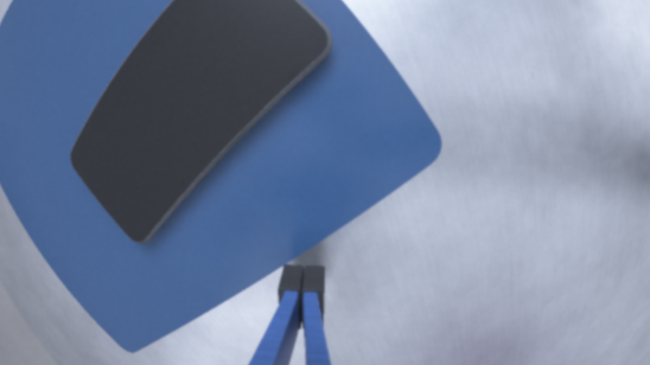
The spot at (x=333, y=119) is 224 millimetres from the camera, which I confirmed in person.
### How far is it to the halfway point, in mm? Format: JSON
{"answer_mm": 112}

